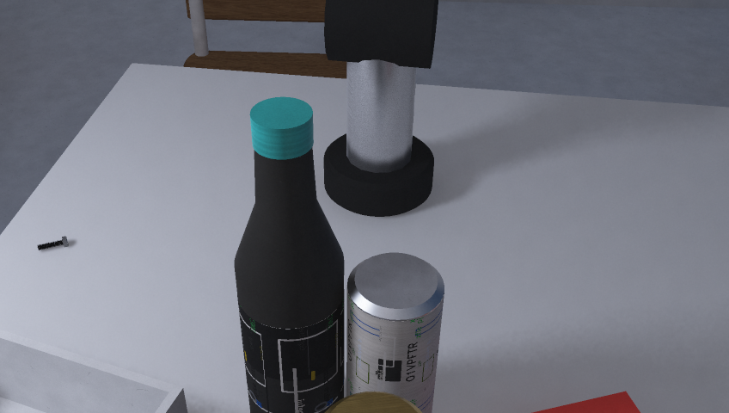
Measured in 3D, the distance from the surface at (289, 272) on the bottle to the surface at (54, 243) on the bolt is 323mm.
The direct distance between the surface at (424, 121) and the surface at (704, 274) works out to 312mm.
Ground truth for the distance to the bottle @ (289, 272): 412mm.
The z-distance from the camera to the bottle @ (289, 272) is 412mm.
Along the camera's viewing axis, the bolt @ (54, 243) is 654mm out.
